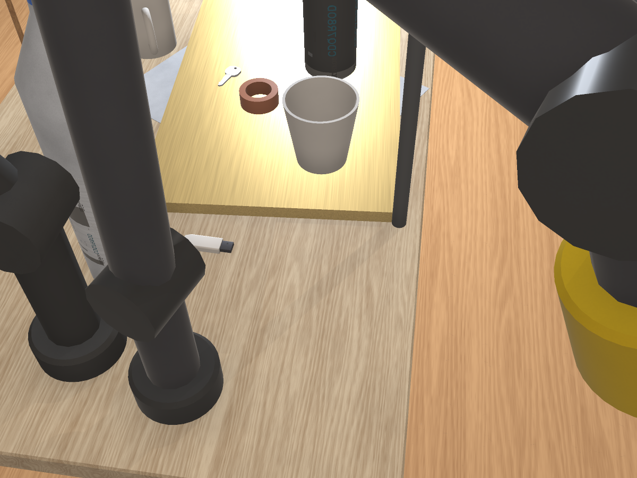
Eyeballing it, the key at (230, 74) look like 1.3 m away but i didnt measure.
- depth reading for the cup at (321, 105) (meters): 0.8
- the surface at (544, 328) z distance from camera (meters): 1.6
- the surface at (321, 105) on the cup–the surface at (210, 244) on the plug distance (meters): 0.2
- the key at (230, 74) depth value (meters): 0.92
